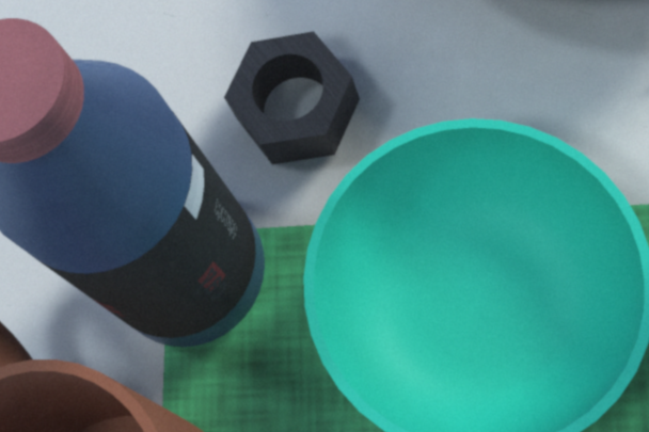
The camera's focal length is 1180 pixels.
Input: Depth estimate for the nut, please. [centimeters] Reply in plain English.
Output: The distance between the lens and the nut is 41.5 cm.
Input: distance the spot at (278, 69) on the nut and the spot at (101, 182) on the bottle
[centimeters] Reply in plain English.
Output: The direct distance between the spot at (278, 69) on the nut and the spot at (101, 182) on the bottle works out to 14.4 cm.
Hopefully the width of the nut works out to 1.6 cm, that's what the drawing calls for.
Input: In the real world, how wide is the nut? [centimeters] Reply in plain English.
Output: The width of the nut is 3.9 cm.
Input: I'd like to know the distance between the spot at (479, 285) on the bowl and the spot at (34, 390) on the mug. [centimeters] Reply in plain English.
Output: The 3D distance between the spot at (479, 285) on the bowl and the spot at (34, 390) on the mug comes to 14.2 cm.
